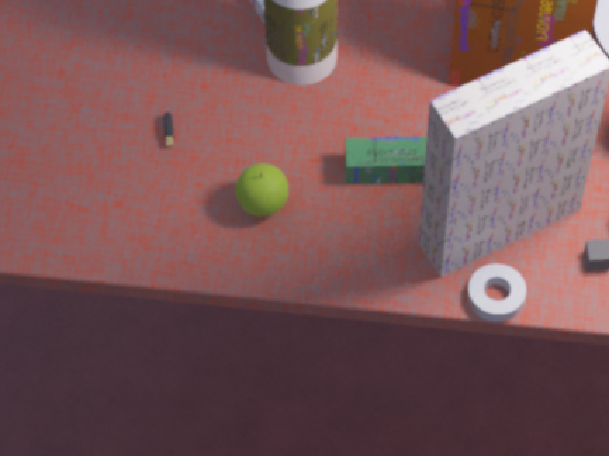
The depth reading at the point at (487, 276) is 2.05 m.
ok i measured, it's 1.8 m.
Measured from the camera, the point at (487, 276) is 1.8 m away.
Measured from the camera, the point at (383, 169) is 1.85 m away.
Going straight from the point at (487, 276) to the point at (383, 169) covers 0.16 m.
